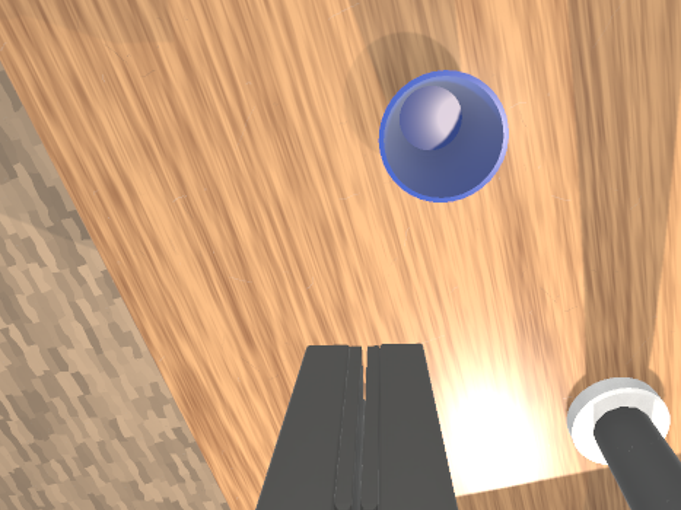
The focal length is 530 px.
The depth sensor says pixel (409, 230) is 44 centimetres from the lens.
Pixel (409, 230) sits 44 centimetres from the camera.
